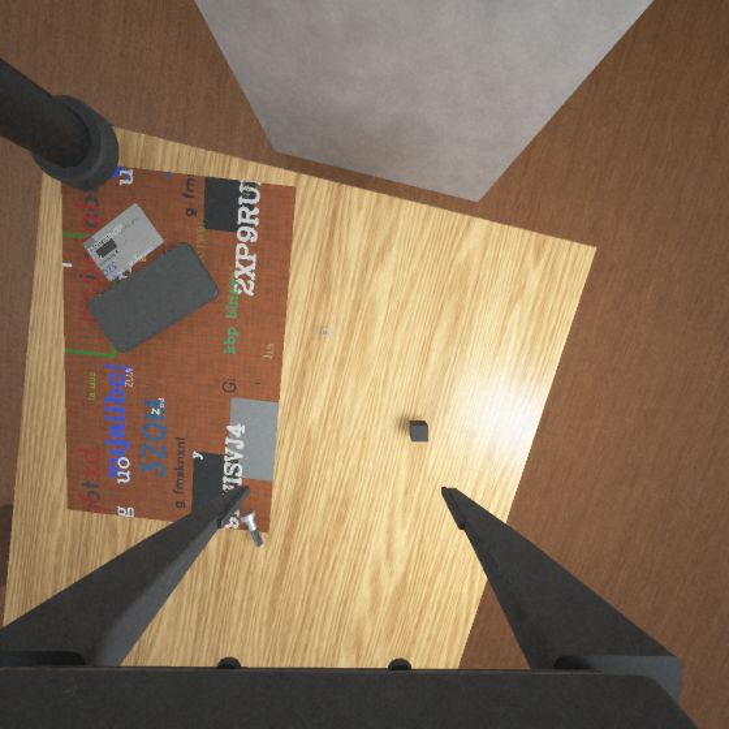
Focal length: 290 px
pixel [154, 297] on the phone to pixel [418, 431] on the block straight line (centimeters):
36.2
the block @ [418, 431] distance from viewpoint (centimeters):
35.7
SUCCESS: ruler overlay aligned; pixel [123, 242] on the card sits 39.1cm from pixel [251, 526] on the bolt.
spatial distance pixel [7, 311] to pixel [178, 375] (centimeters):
123.3
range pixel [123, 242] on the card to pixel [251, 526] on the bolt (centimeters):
39.1
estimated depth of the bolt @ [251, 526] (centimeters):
38.4
